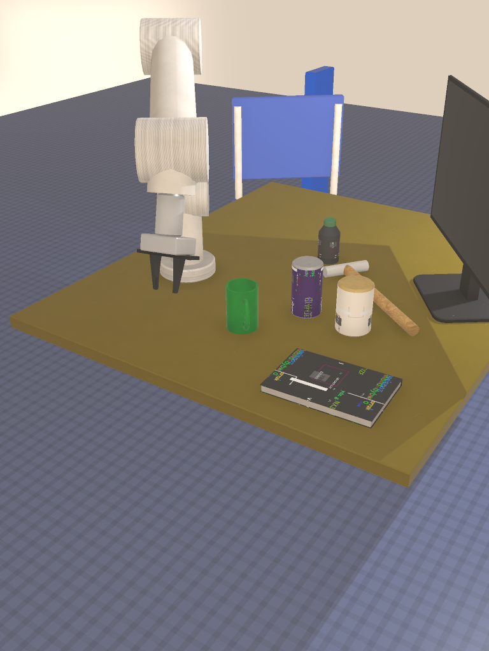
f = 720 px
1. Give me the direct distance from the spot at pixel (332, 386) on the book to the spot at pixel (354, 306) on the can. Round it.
From the spot at pixel (332, 386) on the book to the spot at pixel (354, 306) on the can it is 0.21 m.
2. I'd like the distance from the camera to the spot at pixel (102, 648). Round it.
Seen from the camera, the spot at pixel (102, 648) lies at a depth of 1.64 m.
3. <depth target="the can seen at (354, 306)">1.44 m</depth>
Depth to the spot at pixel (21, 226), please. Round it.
The spot at pixel (21, 226) has a depth from the camera of 3.84 m.
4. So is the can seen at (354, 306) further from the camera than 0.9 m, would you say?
yes
